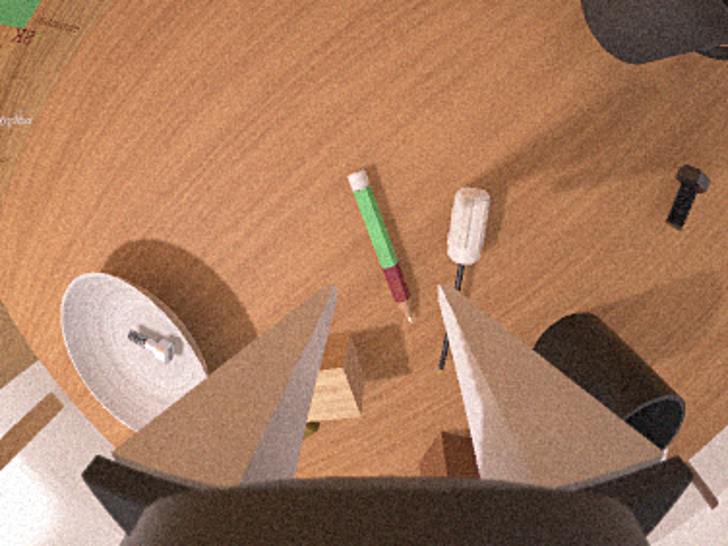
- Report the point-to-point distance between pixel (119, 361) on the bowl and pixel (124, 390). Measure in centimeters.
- ~2.7 centimeters
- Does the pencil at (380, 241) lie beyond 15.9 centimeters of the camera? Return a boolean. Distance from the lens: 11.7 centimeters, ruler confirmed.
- false
